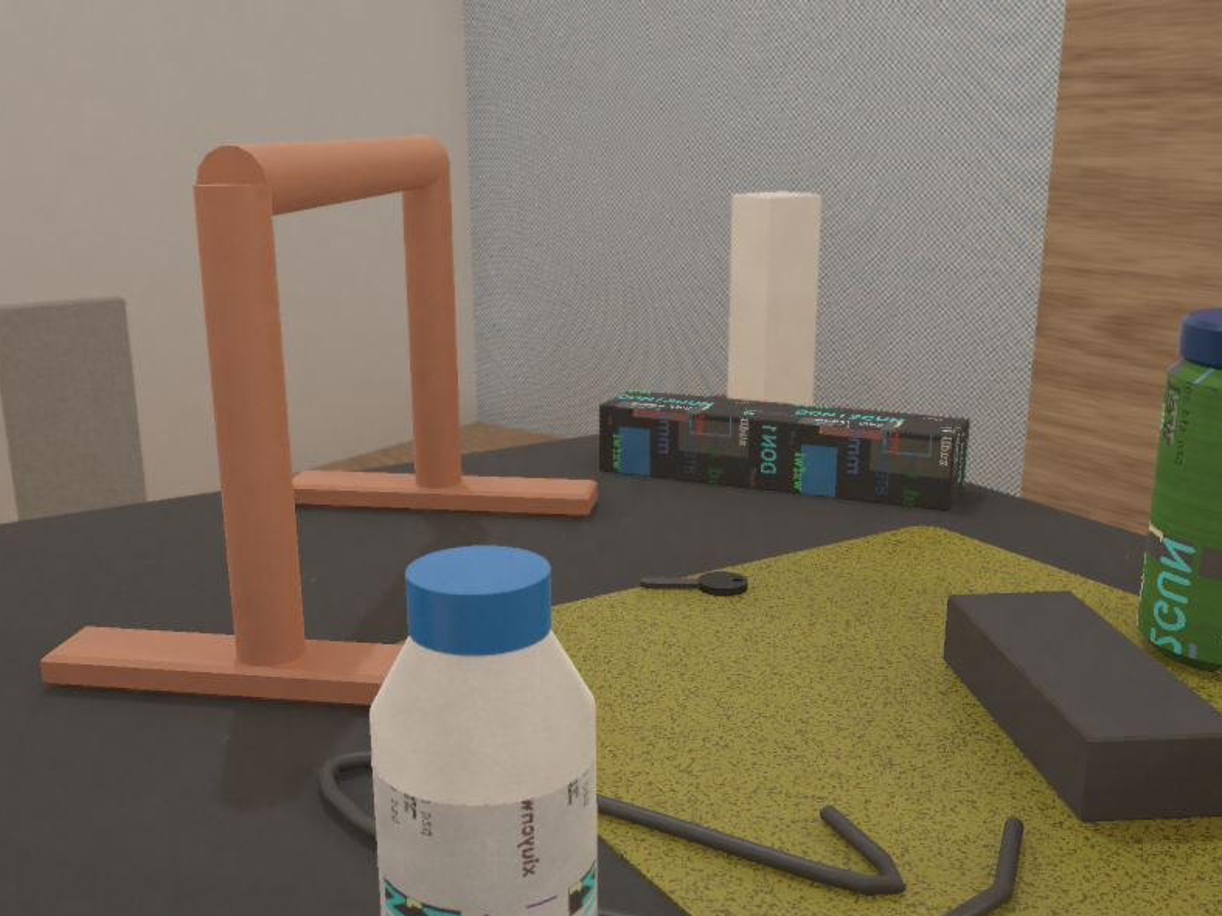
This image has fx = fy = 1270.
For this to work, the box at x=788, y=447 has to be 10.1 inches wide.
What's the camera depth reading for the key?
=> Around 20.9 inches.
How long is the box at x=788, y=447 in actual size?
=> About 7.7 inches, I think.
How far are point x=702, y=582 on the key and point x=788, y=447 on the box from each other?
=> Somewhere around 6.3 inches.
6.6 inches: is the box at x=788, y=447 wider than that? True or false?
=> False.
